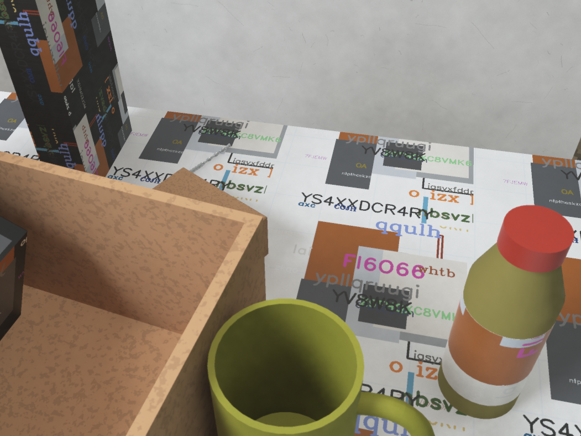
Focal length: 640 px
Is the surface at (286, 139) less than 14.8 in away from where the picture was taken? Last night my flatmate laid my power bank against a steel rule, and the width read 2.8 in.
No.
